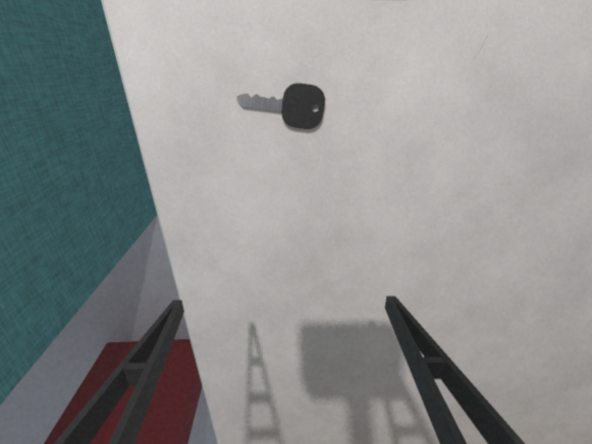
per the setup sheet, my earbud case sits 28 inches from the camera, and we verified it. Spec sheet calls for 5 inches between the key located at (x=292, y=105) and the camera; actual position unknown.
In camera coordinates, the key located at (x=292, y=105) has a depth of 7 inches.
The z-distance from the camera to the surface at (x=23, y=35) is 20 inches.
